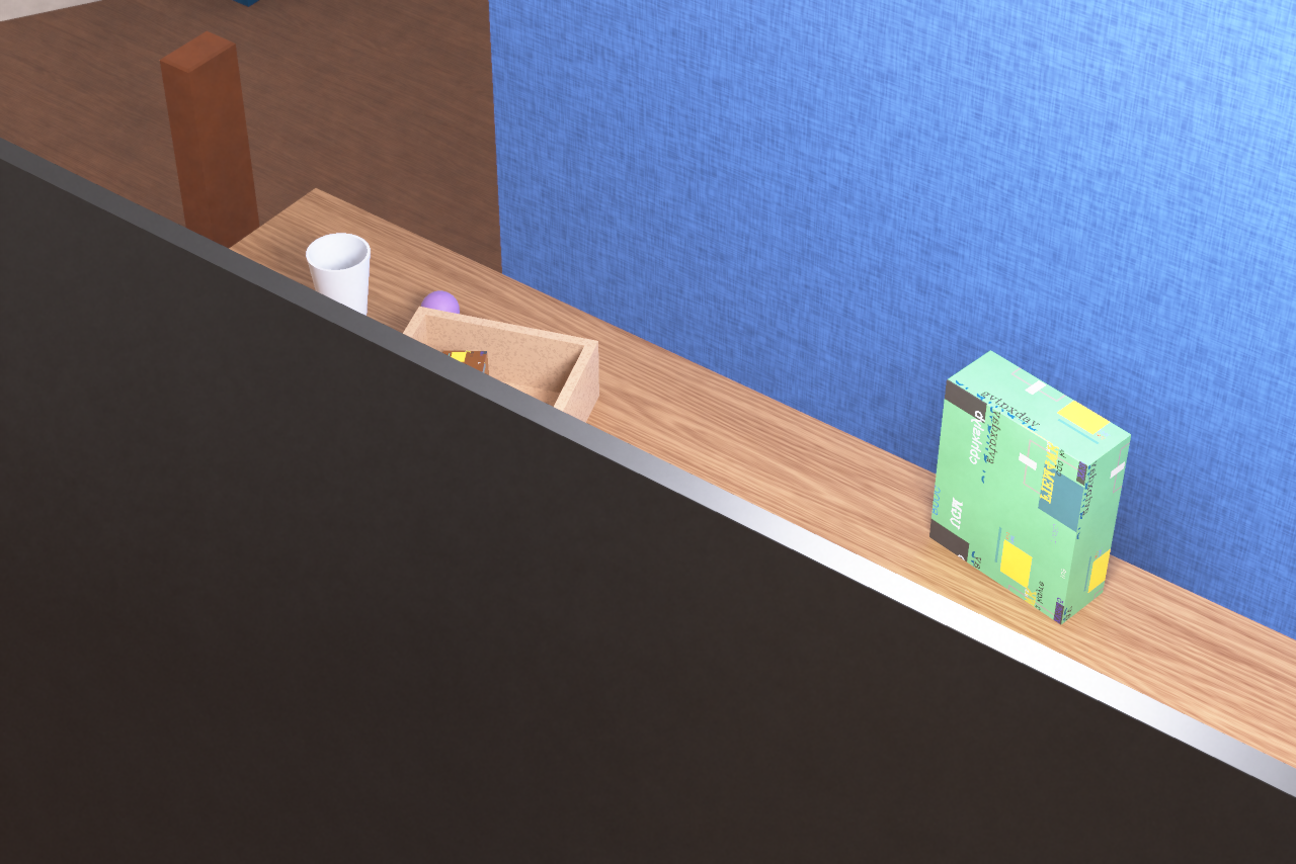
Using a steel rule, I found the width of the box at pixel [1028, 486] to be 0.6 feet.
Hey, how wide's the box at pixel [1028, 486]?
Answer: 0.6 feet
